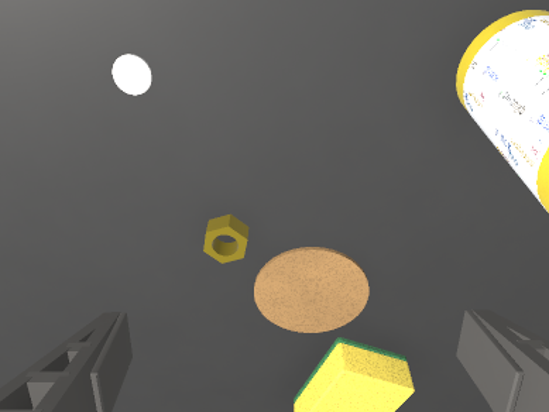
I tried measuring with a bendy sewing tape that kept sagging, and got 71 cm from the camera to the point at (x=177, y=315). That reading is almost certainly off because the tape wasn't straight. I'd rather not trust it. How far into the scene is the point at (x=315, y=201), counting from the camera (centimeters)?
35.1 cm or so.

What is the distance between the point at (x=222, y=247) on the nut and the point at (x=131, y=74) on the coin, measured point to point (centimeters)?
Looks like 14.4 cm.

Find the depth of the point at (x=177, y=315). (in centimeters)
42.1 cm from the camera.

